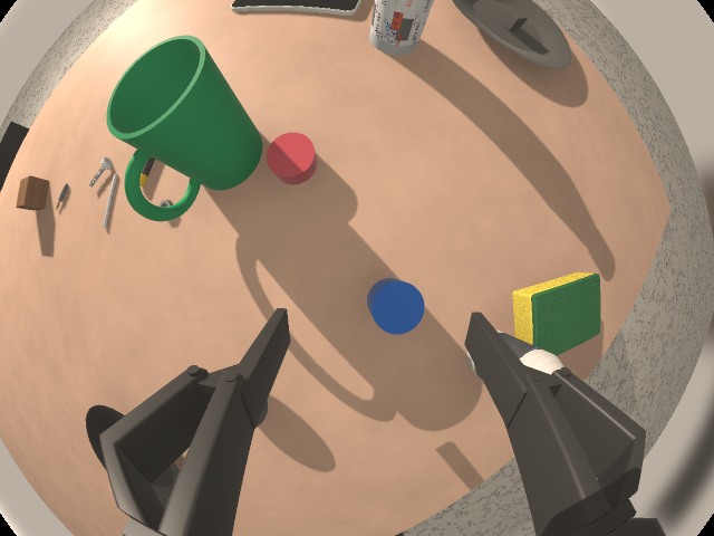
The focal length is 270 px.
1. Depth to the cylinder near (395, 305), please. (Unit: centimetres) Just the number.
17.4
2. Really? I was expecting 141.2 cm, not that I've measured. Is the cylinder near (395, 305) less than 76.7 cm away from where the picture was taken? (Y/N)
Y
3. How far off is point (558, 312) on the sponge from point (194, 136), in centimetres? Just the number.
28.8
